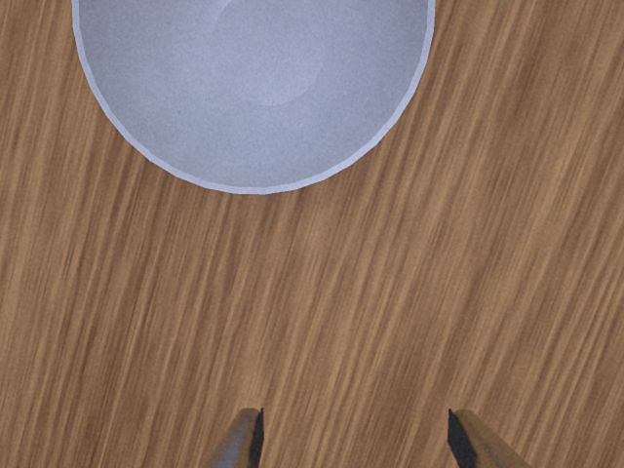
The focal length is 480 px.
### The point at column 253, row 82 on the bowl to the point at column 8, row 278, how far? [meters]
Measured point to point, the point at column 253, row 82 on the bowl and the point at column 8, row 278 are 0.183 m apart.

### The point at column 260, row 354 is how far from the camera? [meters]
The distance from the camera to the point at column 260, row 354 is 0.278 m.

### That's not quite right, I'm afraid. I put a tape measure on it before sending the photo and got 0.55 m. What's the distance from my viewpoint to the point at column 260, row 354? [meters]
The point at column 260, row 354 is at a depth of 0.55 m.

